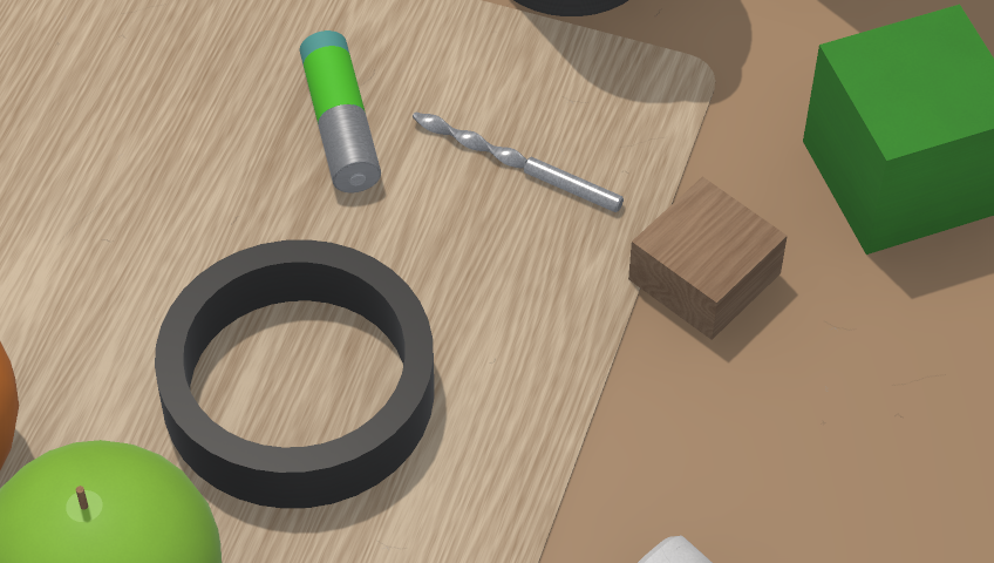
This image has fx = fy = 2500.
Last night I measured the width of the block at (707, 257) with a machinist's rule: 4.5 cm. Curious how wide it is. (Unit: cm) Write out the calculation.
True size = 4.5 cm, as given
So the width is 4.5 cm.
